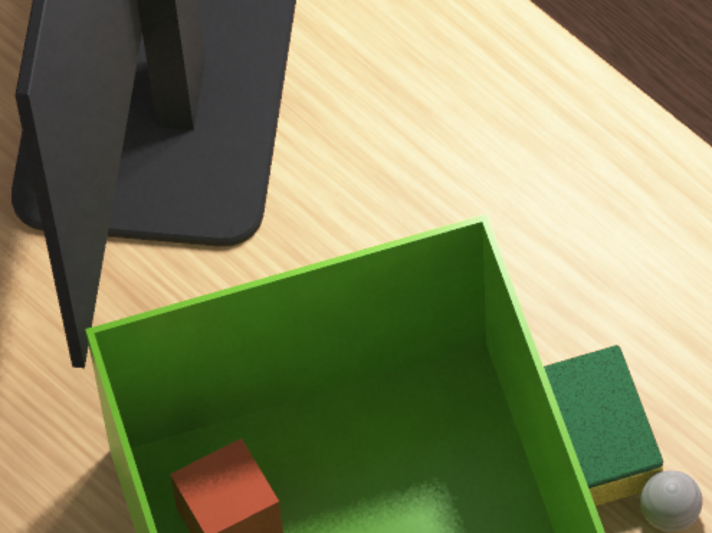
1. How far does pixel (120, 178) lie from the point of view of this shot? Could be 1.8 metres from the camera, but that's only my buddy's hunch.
It's 2.98 metres away.
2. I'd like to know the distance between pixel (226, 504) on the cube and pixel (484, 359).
Roughly 0.21 metres in a straight line.
